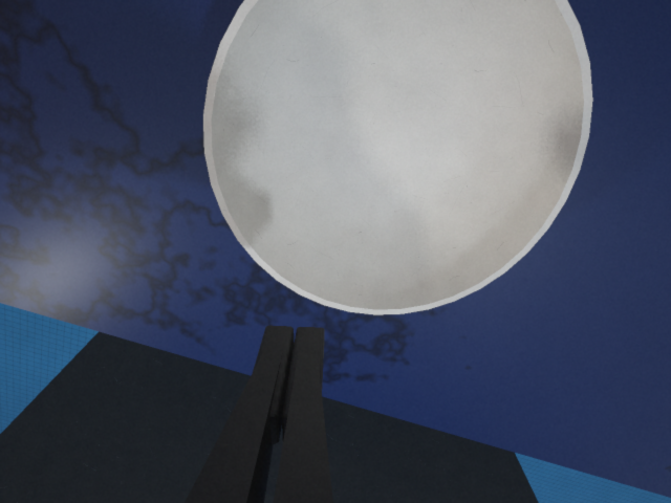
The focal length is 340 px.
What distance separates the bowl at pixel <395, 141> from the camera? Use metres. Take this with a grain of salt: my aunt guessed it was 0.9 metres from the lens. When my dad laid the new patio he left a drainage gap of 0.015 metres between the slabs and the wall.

0.17 metres

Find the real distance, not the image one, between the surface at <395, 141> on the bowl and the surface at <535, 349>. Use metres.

0.17 metres

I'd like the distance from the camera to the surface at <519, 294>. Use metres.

0.21 metres

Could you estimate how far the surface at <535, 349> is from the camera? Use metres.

0.23 metres

